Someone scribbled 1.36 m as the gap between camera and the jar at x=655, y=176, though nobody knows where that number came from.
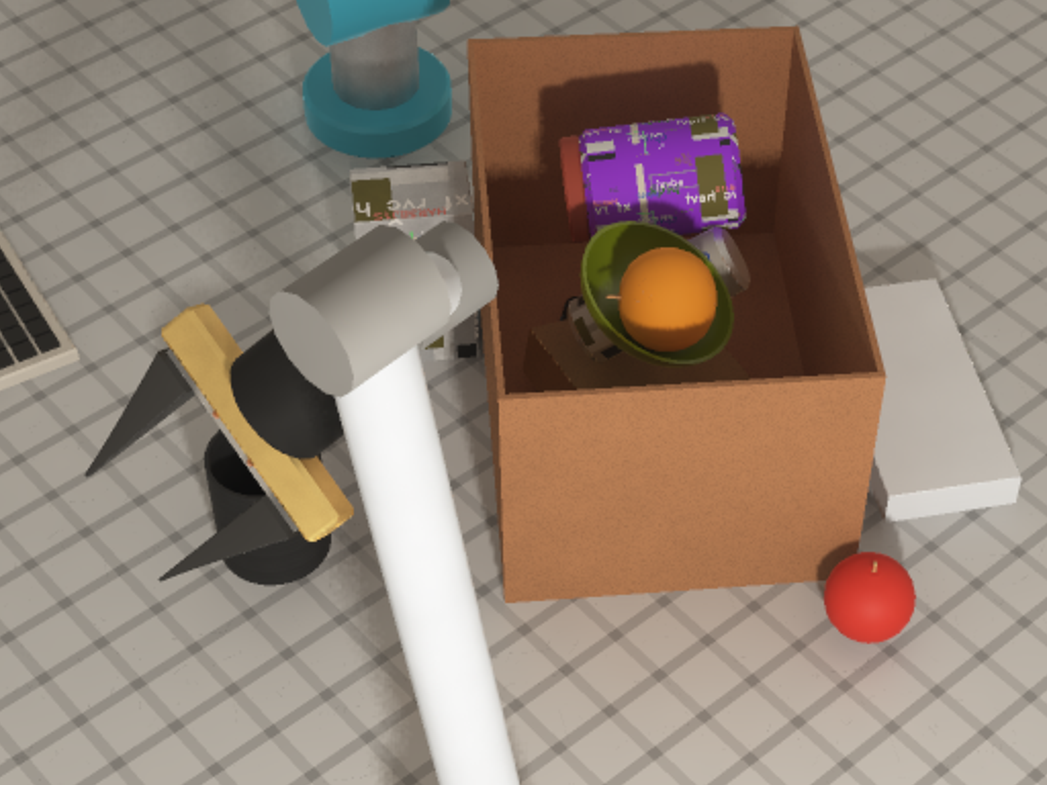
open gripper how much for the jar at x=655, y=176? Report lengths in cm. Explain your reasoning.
Depth: about 161.8 cm
Edges: (646, 124), (658, 224)
Span in the image = sqrt((658 - 646)^2 + (224 - 124)^2) = 101 px
Focal length: about 2180 px
True span = depth * span in the image / focal length = 161.8 * 101 / 2180 = 7.5 cm
